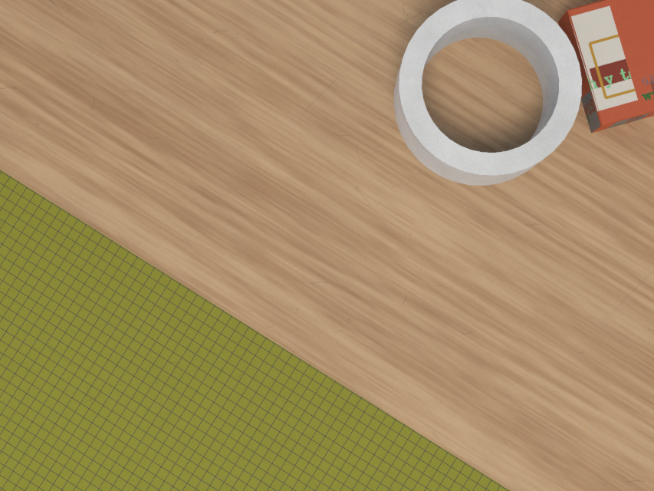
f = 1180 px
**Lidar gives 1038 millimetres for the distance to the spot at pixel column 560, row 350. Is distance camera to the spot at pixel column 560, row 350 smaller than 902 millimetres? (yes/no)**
No.

